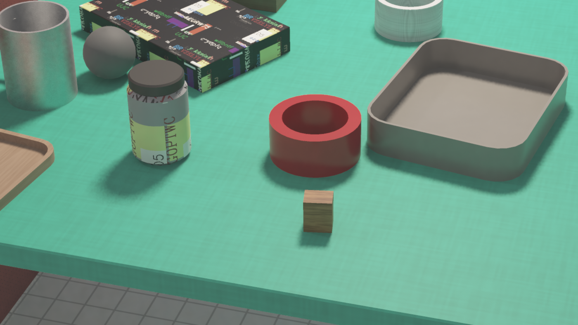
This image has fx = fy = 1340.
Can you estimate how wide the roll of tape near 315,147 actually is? 0.1 meters
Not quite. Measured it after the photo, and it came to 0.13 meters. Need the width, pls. 0.13 meters
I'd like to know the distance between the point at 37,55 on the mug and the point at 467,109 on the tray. 0.66 meters
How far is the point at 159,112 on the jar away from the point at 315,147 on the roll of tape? 0.22 meters
